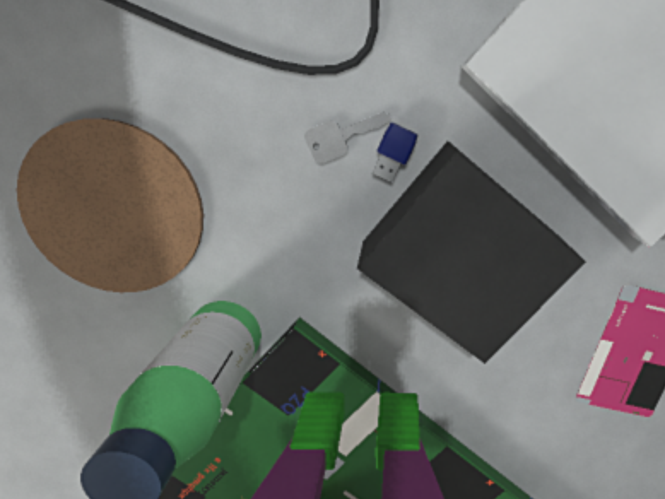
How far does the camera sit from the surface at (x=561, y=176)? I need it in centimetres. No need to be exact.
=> 25
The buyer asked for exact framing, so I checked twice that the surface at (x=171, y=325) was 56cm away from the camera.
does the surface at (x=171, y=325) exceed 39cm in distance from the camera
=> yes
